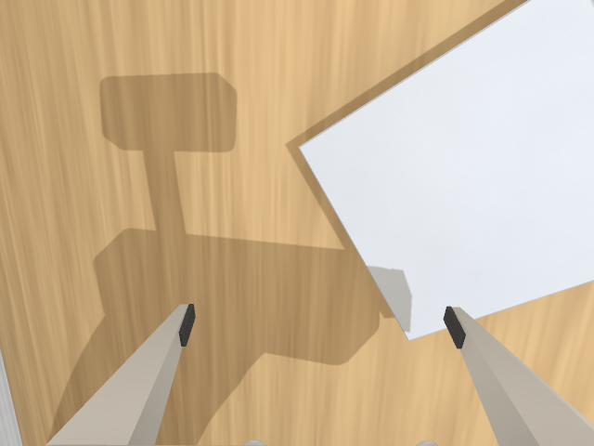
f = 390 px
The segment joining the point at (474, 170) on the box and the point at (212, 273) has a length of 6.4in.
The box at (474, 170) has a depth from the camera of 6.2in.
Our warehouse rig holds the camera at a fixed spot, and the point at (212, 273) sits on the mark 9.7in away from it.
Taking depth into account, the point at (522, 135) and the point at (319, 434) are 8.3in apart.
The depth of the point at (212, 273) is 9.7in.
